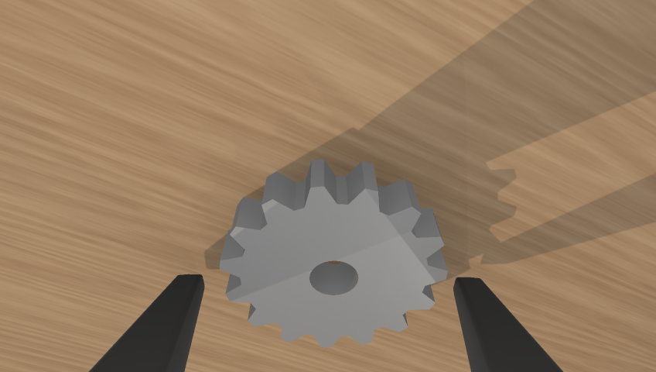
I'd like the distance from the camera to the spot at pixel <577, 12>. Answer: 3.6 inches.
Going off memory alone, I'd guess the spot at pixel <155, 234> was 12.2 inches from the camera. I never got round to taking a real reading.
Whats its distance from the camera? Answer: 4.9 inches.
